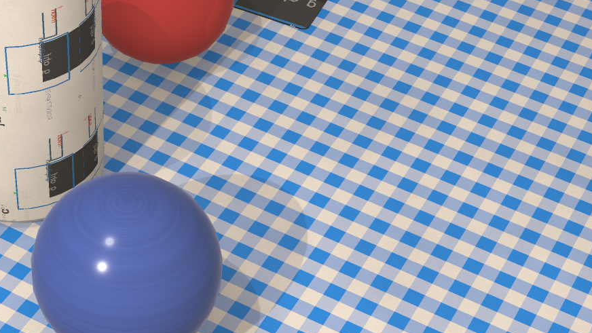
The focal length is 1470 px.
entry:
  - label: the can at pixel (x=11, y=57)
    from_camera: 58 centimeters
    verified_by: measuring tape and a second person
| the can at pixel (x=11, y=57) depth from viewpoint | 58 centimeters |
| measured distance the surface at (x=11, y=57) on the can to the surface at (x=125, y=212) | 8 centimeters |
